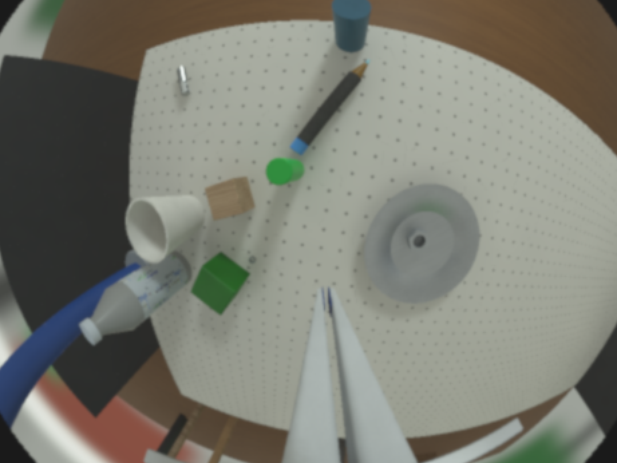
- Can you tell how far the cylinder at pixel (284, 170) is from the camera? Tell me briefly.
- 203 millimetres, roughly.
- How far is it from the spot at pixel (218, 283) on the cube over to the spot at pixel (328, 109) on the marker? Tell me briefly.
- Estimated: 249 millimetres.
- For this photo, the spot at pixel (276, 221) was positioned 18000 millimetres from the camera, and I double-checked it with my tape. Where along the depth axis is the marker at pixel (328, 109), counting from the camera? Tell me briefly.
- About 227 millimetres.
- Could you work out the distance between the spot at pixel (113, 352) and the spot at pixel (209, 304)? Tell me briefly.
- roughly 547 millimetres
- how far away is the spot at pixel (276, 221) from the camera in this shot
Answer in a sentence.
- 18000 millimetres can't be right. It looks like about 293 millimetres.
